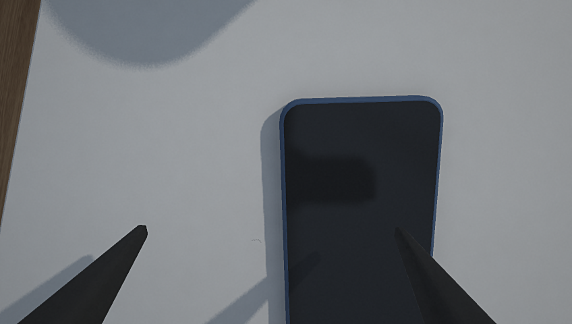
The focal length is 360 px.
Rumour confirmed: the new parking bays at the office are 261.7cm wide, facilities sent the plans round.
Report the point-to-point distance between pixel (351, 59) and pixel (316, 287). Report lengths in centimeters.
10.8cm
